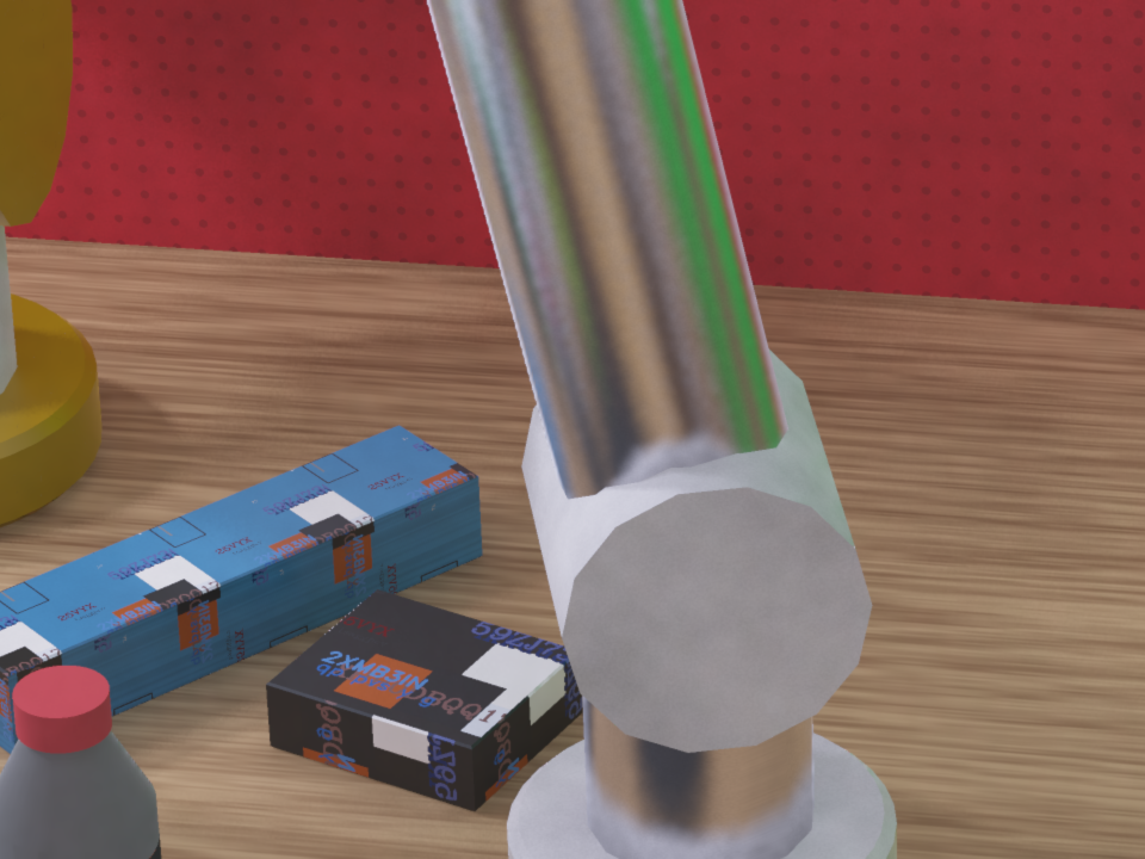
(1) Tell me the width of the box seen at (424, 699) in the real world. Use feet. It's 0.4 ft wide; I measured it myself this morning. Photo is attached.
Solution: 0.4
